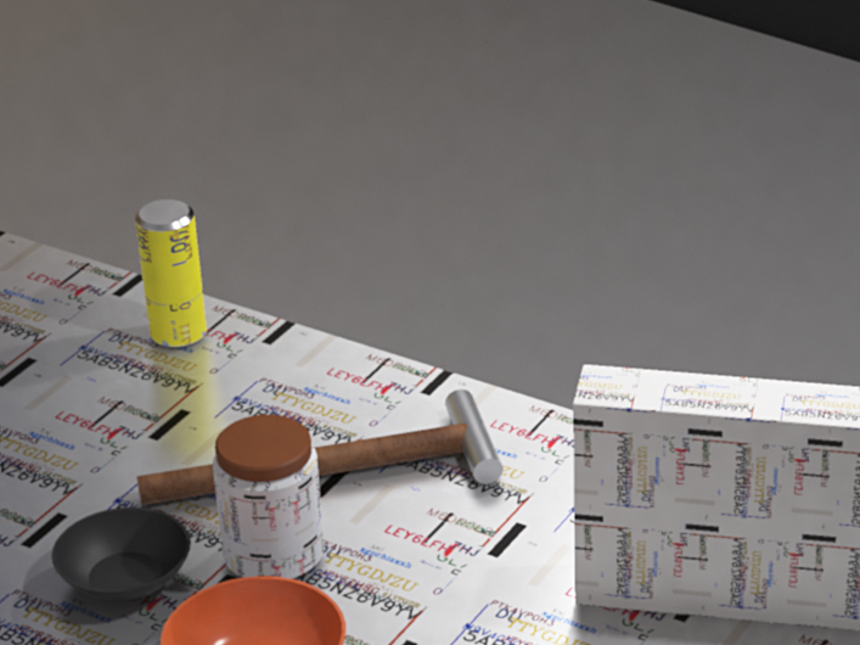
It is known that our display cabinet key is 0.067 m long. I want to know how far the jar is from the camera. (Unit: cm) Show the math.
Physical size: about 13.1 cm
Edge pixels: (261, 415), (274, 575)
Size in the image = sqrt((274 - 261)^2 + (575 - 415)^2) = 161 px
Focal length: about 2460 px
Depth = focal length * physical size / size in the image = 2460 * 13.1 / 161 = 200.2 cm
